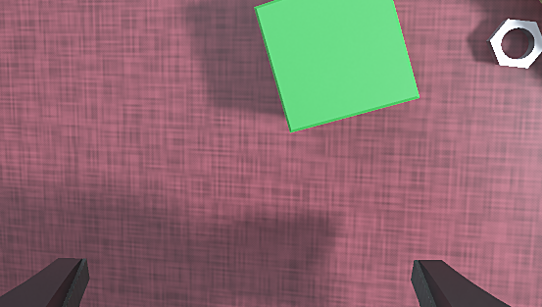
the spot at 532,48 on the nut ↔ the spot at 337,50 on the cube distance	5.9 centimeters
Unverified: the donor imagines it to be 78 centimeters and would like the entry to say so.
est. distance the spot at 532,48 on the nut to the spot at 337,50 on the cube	5.9 centimeters
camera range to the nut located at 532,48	15.3 centimeters
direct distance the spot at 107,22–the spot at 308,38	8.1 centimeters
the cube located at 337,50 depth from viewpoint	13.7 centimeters
